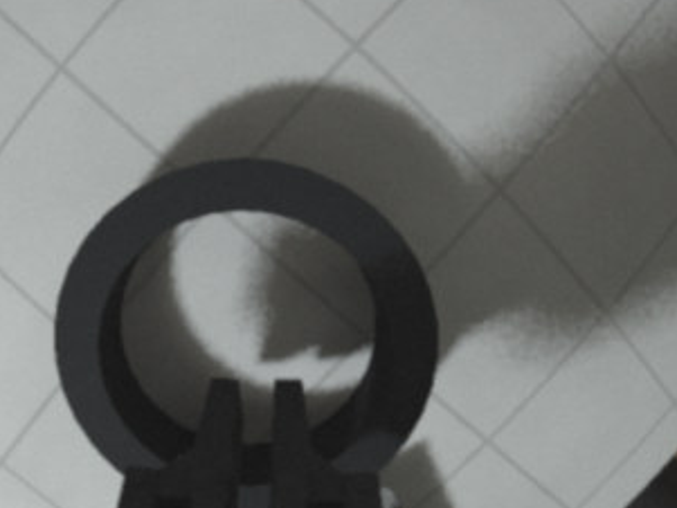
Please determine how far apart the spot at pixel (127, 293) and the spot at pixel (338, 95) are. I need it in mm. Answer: 83 mm
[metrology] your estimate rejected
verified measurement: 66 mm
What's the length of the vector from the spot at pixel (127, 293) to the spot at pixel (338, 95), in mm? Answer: 66 mm
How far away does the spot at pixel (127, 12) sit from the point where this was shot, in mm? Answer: 108 mm
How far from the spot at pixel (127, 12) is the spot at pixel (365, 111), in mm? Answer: 59 mm
